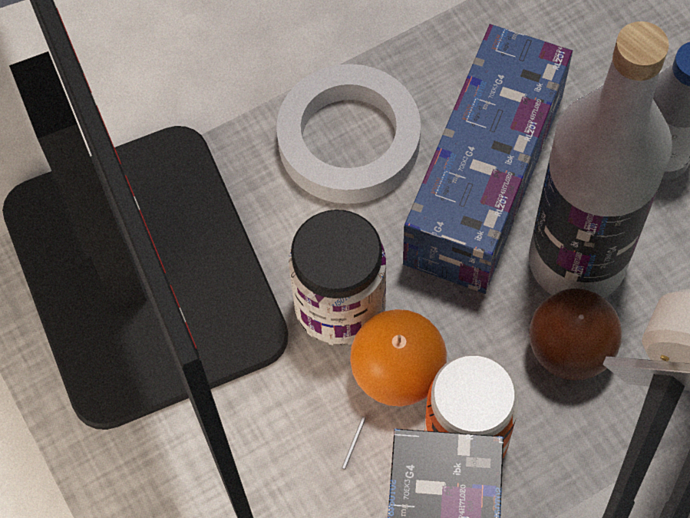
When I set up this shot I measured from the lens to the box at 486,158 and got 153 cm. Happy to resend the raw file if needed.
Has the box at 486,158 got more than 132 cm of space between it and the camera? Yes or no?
Yes
